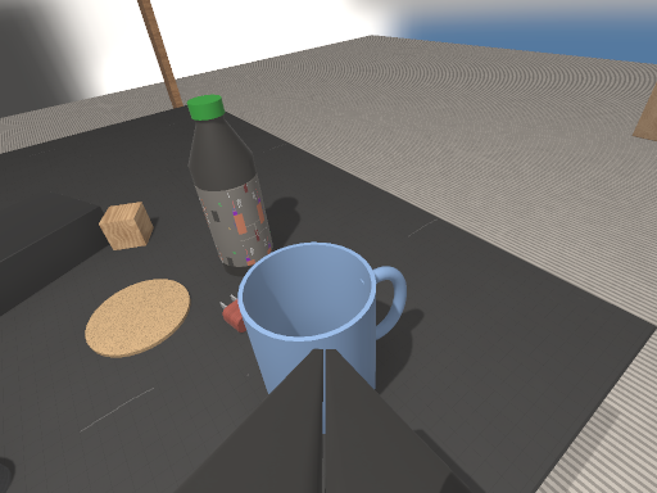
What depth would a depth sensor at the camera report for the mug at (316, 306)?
12 in
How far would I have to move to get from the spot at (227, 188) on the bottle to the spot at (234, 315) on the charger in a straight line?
5 in
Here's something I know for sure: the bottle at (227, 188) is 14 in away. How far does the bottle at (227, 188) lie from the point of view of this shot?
14 in
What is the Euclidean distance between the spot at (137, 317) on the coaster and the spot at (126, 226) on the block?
6 in
